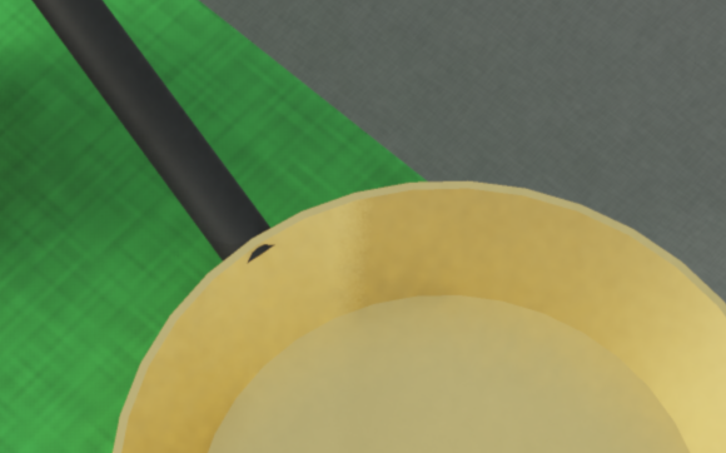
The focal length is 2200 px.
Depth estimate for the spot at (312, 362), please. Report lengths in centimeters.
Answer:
The depth is 81.8 cm.
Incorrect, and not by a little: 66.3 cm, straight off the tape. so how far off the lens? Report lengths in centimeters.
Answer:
Using the given value, 66.3 cm.
